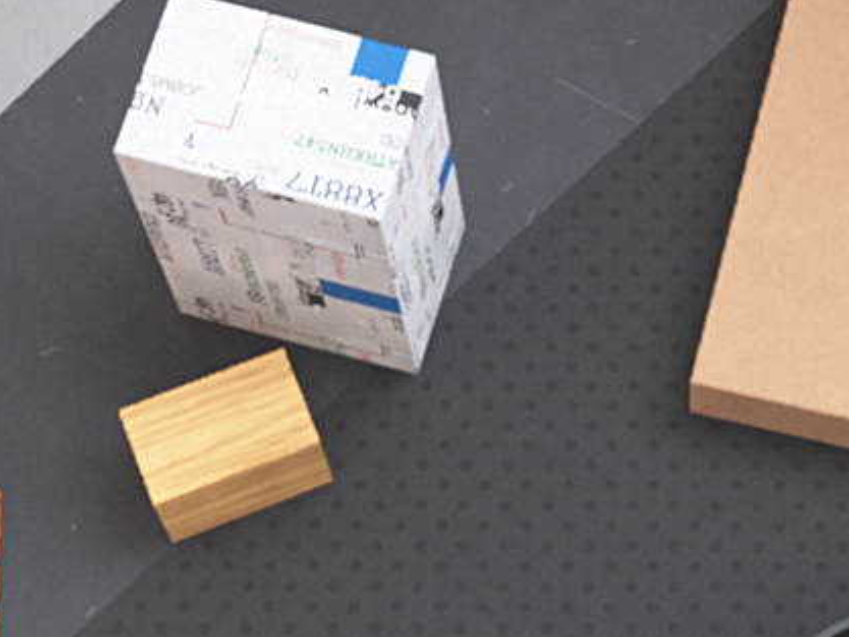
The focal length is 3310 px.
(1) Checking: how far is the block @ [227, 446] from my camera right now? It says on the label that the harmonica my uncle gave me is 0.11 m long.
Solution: around 1.2 m
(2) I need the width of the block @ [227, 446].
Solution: around 0.06 m
